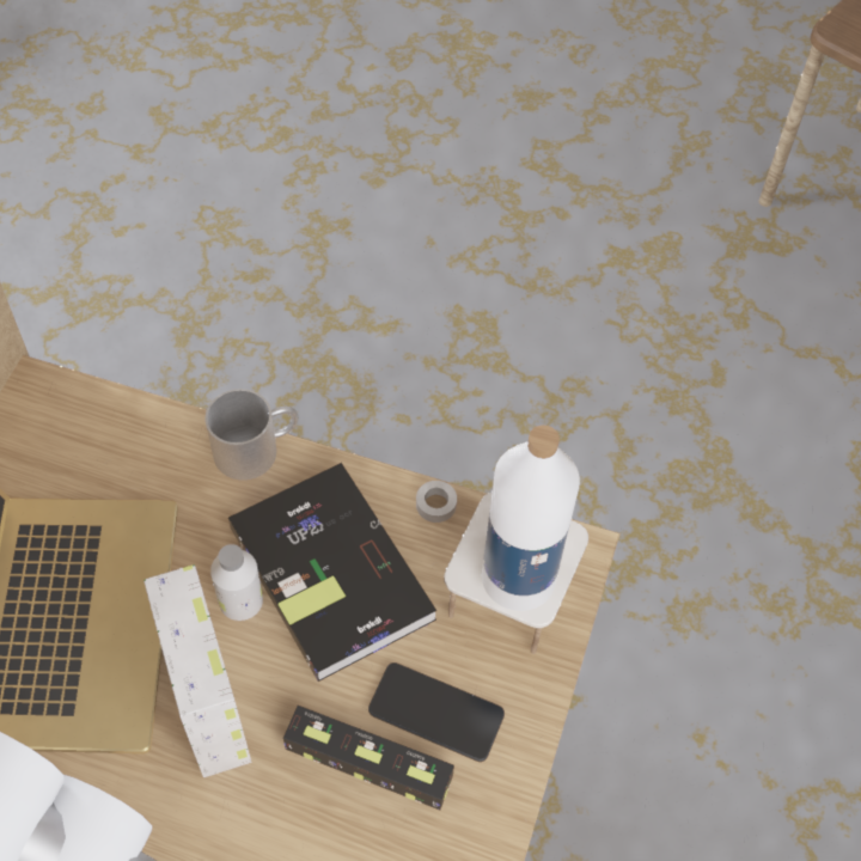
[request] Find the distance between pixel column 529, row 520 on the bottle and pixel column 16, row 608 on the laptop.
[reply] 0.7 m.
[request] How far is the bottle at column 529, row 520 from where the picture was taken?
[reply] 1.36 m.
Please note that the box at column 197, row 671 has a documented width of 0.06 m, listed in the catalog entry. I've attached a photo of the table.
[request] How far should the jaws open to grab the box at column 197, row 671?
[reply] 0.06 m.
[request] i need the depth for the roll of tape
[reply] 1.82 m.
